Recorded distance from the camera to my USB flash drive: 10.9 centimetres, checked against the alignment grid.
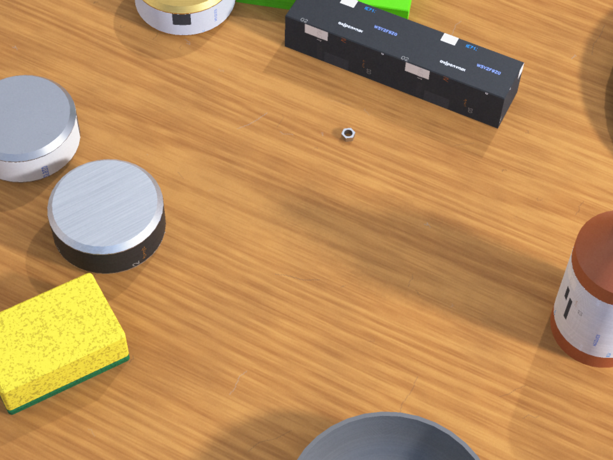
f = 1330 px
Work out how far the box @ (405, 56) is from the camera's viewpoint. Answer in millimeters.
~1054 millimetres

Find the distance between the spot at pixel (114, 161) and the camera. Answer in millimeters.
~996 millimetres

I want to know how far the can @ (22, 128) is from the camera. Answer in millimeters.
~1012 millimetres

